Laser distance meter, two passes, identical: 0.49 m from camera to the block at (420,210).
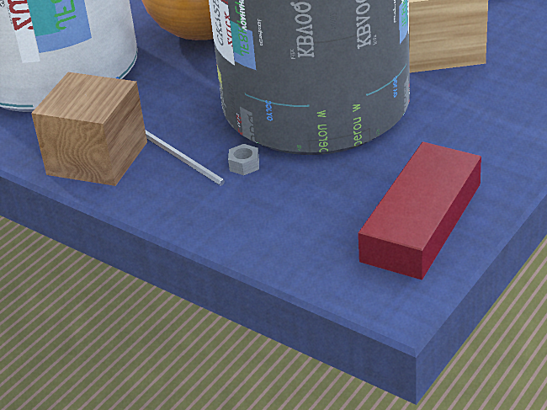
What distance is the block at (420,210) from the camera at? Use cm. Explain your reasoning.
Depth ≈ 49.0 cm (your figure)
So the depth is 49.0 cm.
